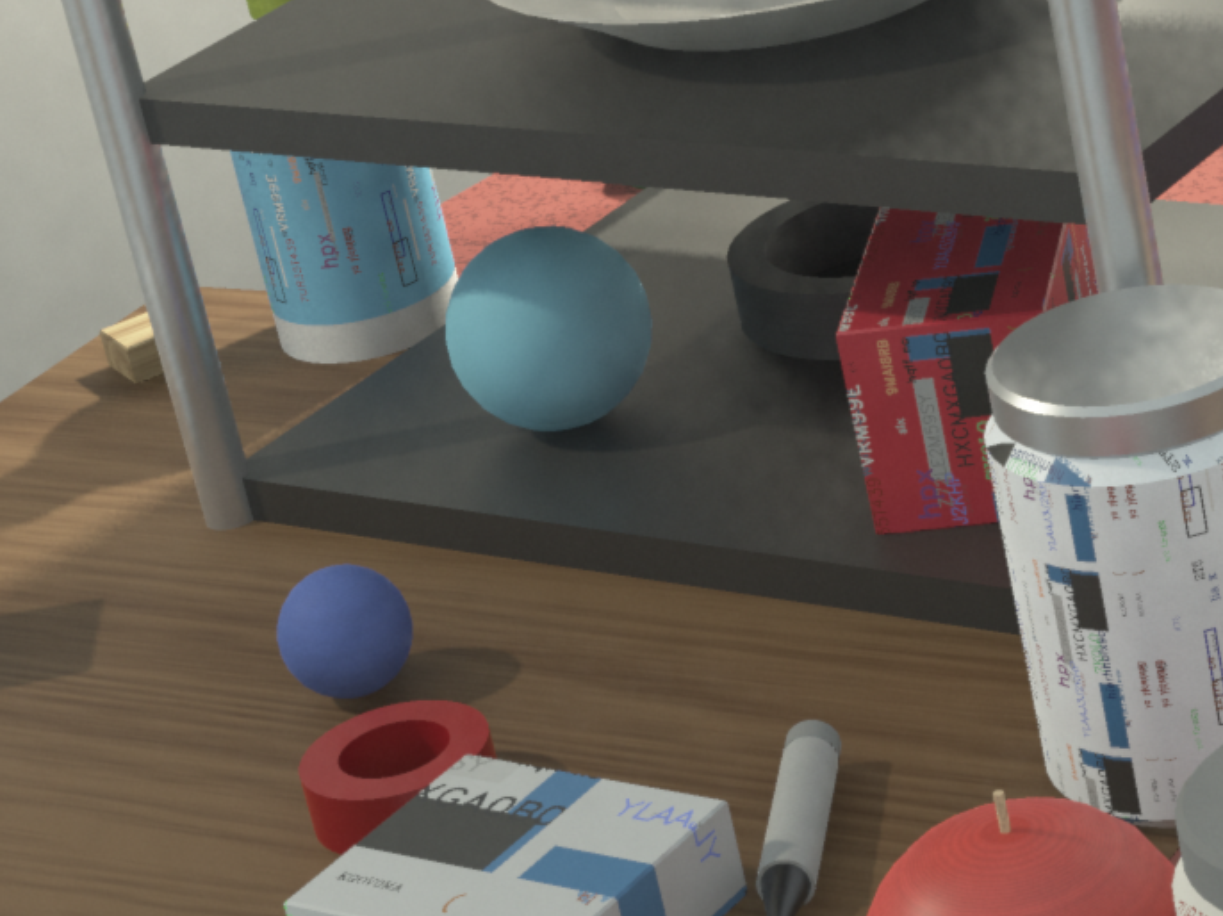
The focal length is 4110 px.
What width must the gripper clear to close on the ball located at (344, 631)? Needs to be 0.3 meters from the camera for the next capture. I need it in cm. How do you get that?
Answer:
Depth: about 121.2 cm
Endpoints: (279, 631), (410, 631)
Size in pixels = 410 - 279 = 131 px
Real size = depth * size in pixels / focal length = 121.2 * 131 / 4110 = 3.9 cm
